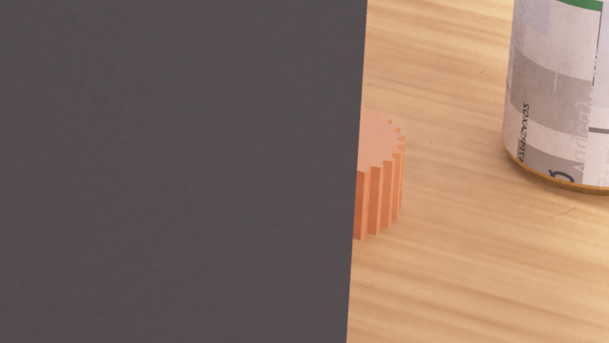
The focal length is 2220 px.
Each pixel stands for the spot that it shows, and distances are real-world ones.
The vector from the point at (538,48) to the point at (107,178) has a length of 0.261 m.
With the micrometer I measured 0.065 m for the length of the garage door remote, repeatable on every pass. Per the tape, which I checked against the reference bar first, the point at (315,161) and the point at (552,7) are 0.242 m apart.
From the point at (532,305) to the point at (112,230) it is 0.218 m.
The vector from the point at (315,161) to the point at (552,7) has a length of 0.242 m.
